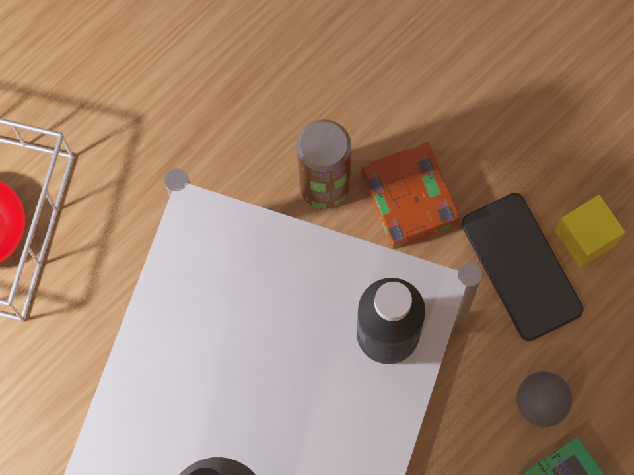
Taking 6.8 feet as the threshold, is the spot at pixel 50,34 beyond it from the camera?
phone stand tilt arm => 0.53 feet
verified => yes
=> nope
